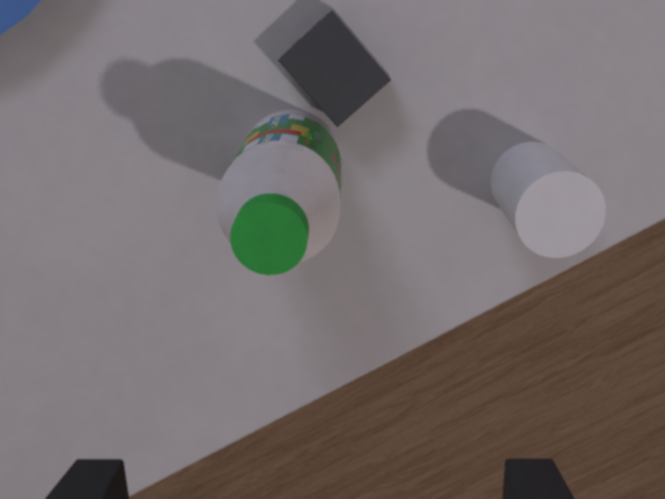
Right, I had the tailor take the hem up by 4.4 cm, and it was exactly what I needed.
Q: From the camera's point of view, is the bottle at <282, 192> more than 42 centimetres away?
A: No
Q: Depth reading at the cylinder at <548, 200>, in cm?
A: 35.1 centimetres
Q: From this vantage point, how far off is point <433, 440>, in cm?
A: 157.6 centimetres
